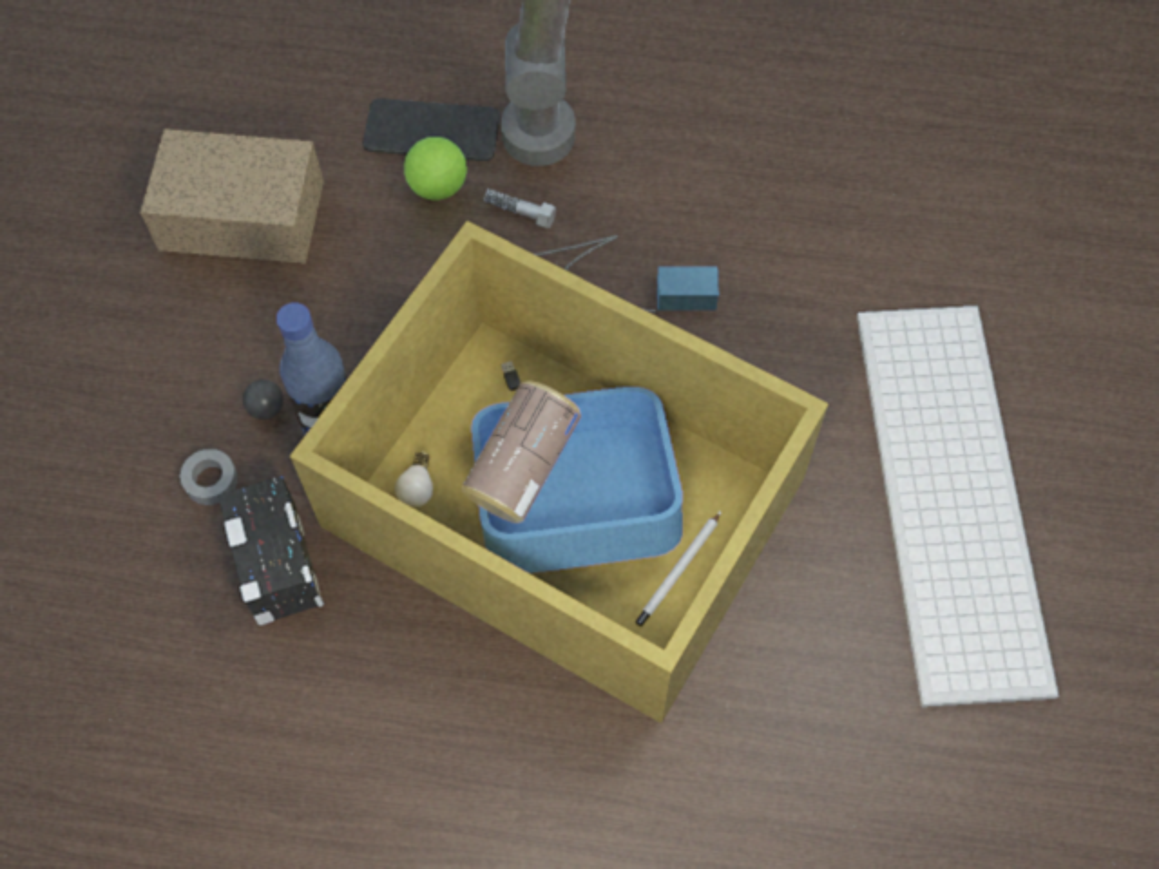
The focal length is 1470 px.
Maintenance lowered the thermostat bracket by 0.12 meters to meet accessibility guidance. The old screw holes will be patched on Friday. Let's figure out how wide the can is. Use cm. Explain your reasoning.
Depth ≈ 136.5 cm
Edge pixels: (492, 435), (551, 467)
Apparent span = √((551 - 492)² + (467 - 435)²) = 67 px
Actual span = depth · apparent span / focal length = 136.5 · 67 / 1470 = 6.2 cm
